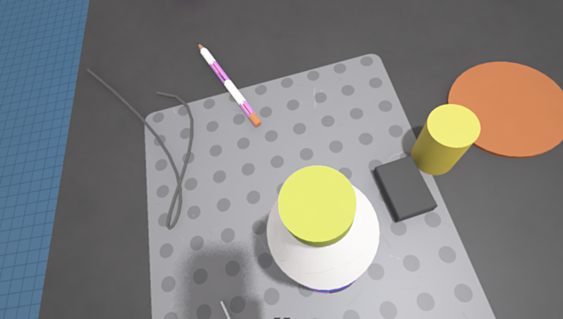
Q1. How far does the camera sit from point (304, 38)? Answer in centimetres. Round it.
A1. 37

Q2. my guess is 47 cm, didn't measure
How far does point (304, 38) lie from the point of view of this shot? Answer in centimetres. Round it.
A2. 37

